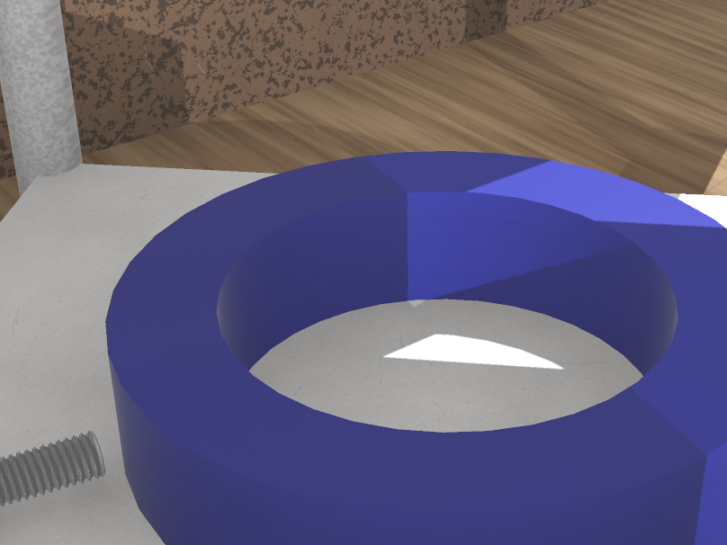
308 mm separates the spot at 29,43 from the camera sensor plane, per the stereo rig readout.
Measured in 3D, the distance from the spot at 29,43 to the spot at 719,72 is 208 mm.
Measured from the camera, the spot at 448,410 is 240 mm away.
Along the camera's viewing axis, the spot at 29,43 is 308 mm out.
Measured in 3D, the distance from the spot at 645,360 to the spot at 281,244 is 69 mm.
